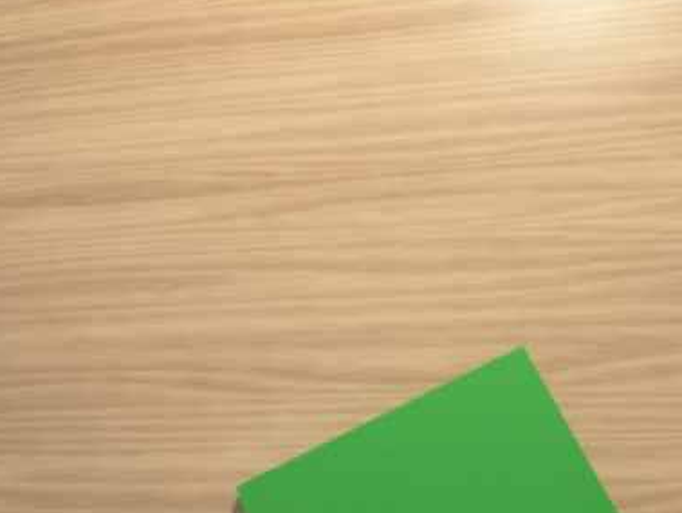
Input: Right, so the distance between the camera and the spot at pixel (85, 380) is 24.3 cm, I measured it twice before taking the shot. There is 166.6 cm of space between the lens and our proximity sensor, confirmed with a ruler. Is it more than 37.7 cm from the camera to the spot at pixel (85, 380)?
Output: No.
